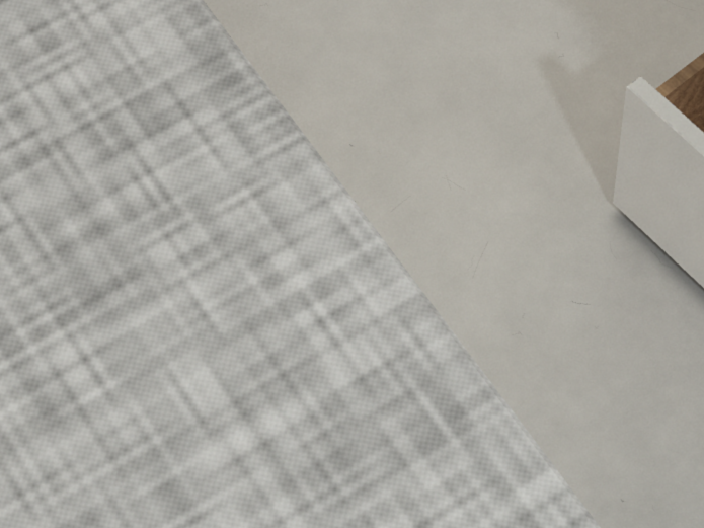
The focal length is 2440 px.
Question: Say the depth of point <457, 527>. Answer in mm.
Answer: It's about 786 mm away.

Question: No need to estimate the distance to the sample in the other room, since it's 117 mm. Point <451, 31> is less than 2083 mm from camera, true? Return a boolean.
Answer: True

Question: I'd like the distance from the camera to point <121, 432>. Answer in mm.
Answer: 807 mm, roughly.

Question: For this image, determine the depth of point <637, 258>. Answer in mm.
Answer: Roughly 1580 mm.

